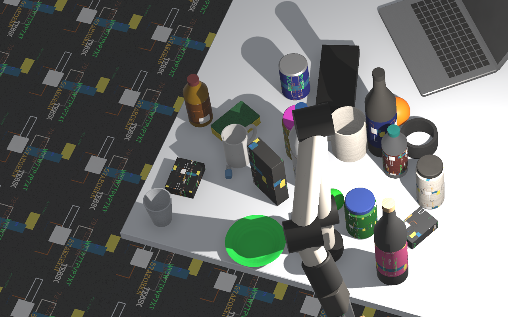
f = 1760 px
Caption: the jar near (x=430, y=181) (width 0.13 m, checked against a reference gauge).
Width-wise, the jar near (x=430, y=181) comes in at 0.13 m.
